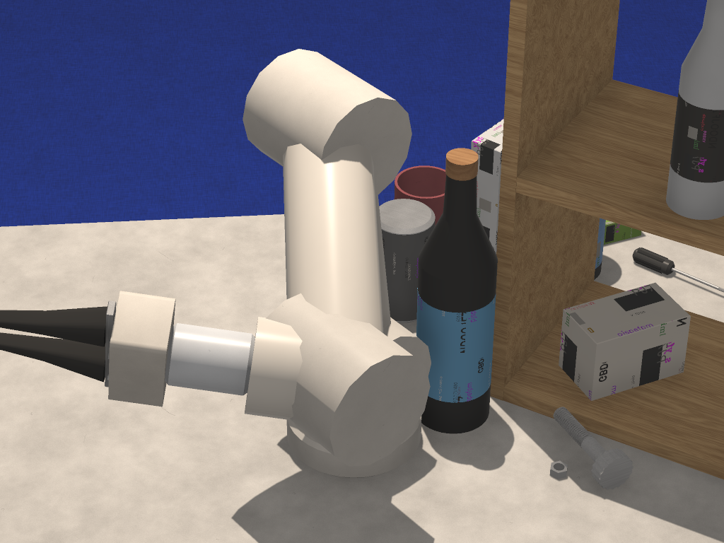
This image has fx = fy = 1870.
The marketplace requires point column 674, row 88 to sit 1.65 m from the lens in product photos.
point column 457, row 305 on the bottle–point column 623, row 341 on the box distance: 0.19 m.
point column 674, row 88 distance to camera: 3.94 m.
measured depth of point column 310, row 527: 1.75 m.
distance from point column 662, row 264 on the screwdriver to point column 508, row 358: 0.29 m.
